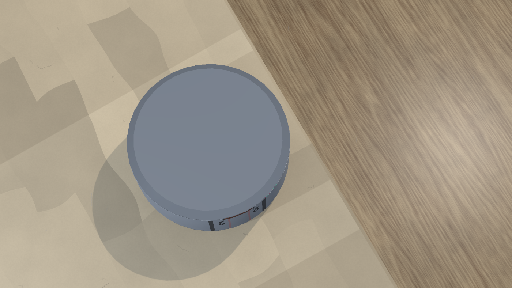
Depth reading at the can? About 499 millimetres from the camera.
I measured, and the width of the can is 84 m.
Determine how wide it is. About 84 millimetres, going by the photo. Is 84 m a typo?
